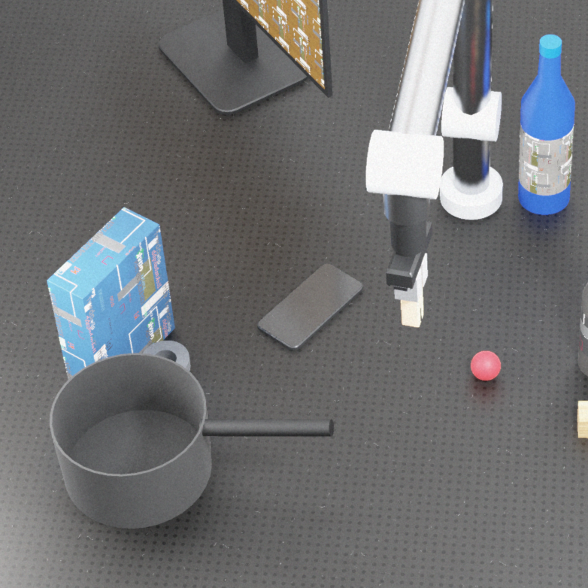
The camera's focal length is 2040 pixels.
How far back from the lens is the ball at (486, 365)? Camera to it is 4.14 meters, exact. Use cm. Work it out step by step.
Depth = 414.0 cm (your figure)
No estimate is needed, so the answer is 414.0 cm.
